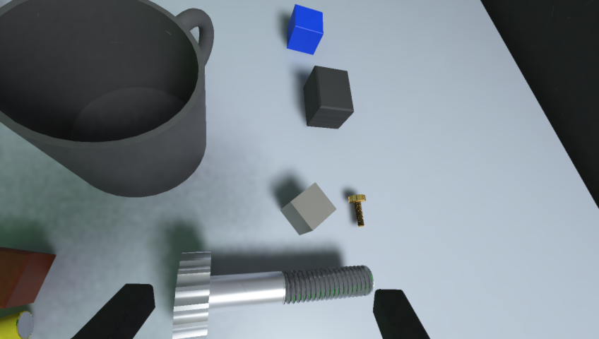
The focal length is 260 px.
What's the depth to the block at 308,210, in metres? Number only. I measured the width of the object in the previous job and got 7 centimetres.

0.18

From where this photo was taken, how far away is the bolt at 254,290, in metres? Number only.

0.15

